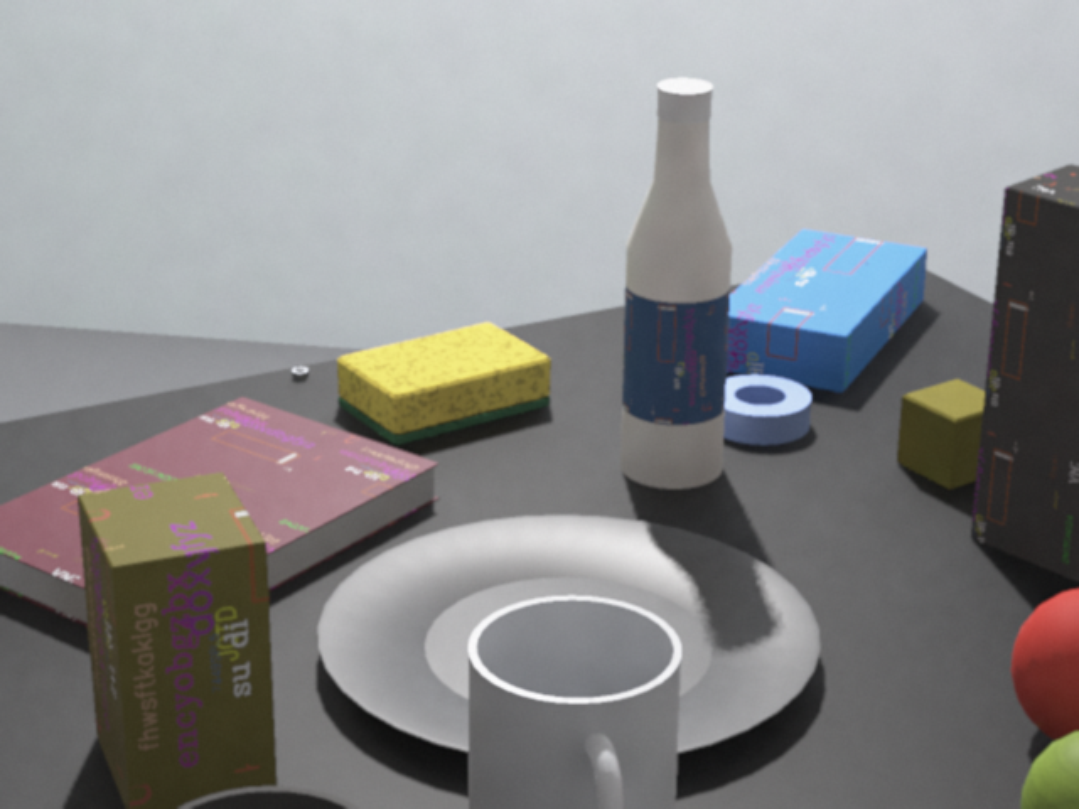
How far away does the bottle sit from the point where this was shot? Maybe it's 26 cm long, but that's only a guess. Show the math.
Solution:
True size ≈ 23.5 cm
Opposite edges: (671, 488), (683, 80)
Size in pixels = √((683 - 671)² + (488 - 80)²) = 408 px
Focal length ≈ 2250 px
Distance = focal length × true size / size in pixels = 2250 × 23.5 / 408 = 129.6 cm
